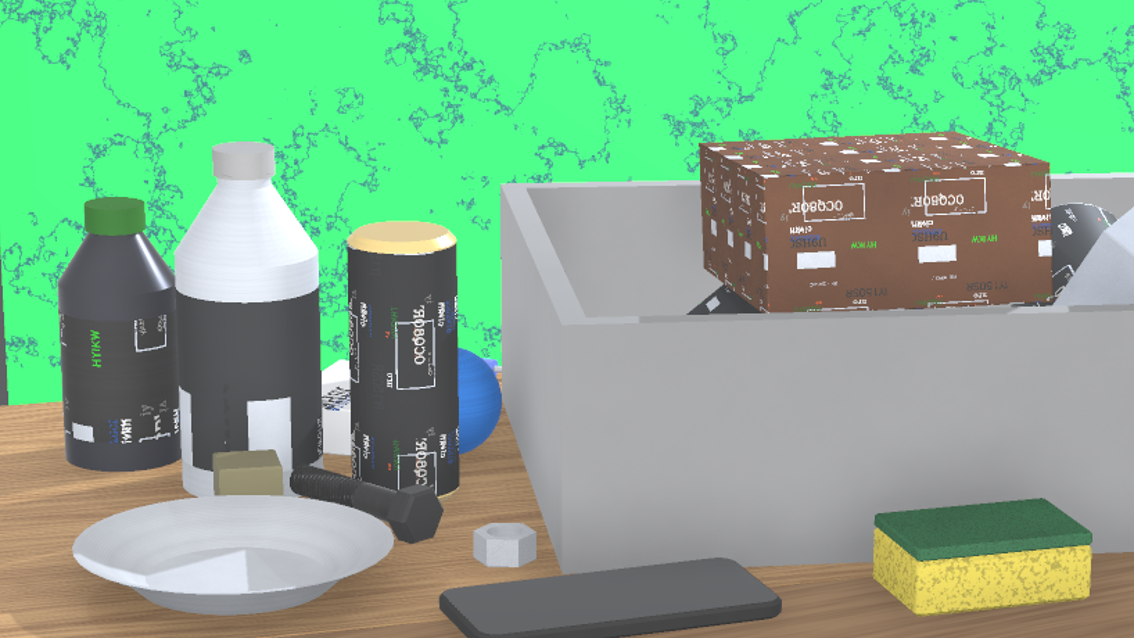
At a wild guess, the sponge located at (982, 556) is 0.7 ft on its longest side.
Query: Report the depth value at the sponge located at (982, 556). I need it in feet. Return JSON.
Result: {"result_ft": 5.2}
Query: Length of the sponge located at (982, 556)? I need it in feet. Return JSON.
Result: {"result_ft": 0.3}
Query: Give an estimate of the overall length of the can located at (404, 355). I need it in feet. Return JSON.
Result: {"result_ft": 0.4}
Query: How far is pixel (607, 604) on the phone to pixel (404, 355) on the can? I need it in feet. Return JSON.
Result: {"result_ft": 0.7}
